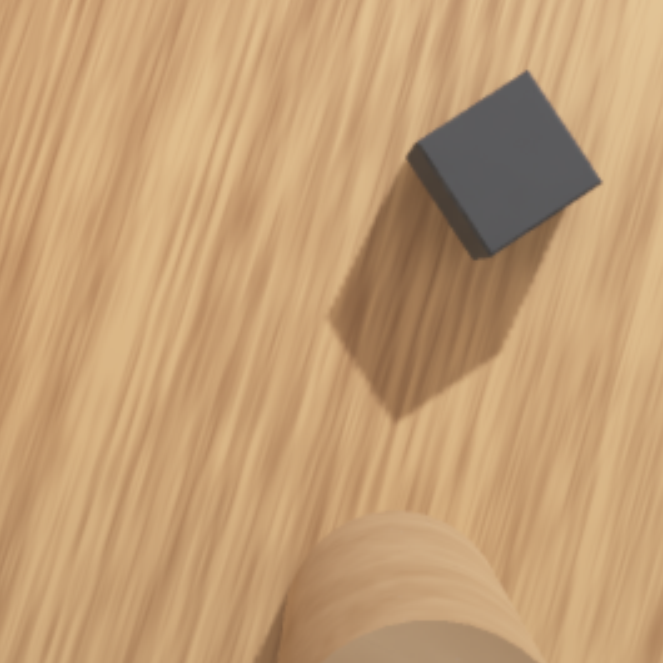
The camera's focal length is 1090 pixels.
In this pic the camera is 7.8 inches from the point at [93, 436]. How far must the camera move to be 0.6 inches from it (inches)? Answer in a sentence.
Going by the figure you gave, it's 7.2 inches.
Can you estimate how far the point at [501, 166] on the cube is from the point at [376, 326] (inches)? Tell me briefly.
Straight line: 1.6 inches.
